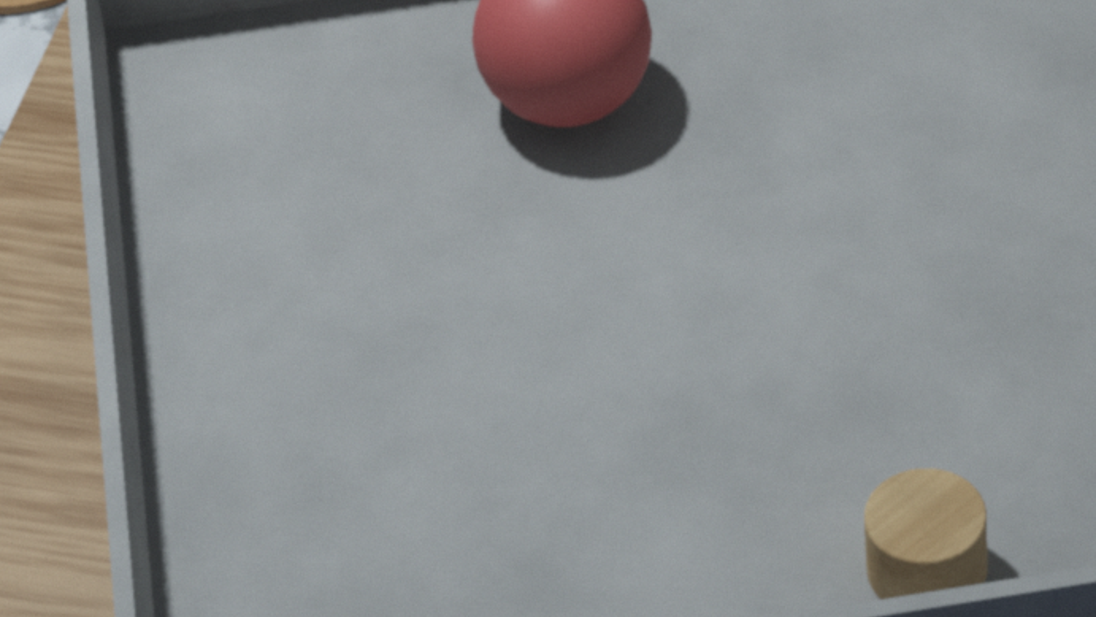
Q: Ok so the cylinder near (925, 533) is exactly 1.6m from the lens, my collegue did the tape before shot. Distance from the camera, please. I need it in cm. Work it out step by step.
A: Distance = 160.0 cm (given)
Answer: 160.0 cm
